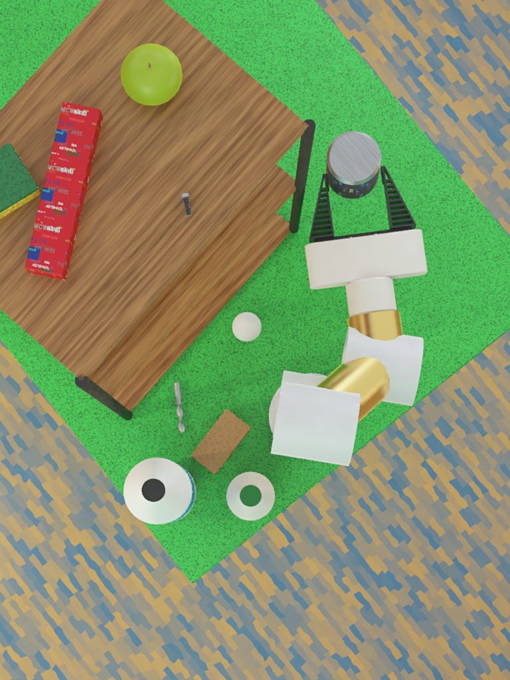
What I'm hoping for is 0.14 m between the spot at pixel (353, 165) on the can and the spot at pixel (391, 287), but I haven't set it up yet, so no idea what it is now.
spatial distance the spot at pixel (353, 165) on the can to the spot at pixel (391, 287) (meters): 0.17
